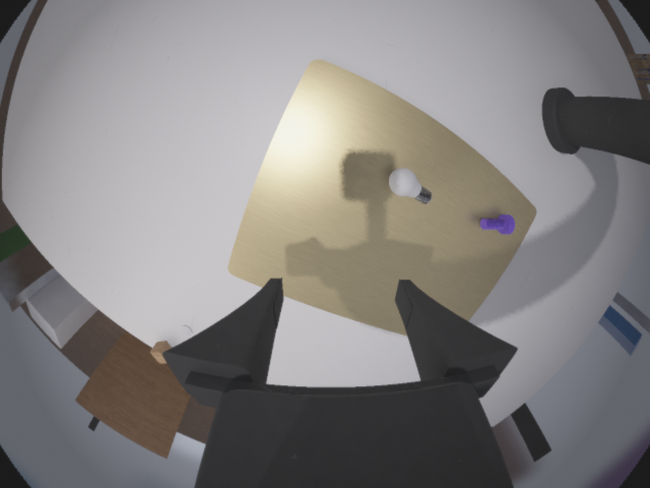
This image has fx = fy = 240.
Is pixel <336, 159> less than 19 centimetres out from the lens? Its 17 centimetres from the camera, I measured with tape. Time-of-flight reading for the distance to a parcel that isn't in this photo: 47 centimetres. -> yes
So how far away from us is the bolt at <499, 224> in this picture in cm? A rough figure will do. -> 18
